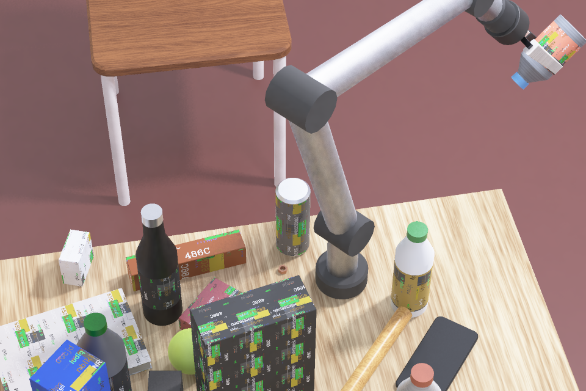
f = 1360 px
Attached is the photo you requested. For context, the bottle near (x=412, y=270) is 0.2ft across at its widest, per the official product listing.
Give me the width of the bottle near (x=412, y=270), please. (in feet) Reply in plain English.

0.2ft

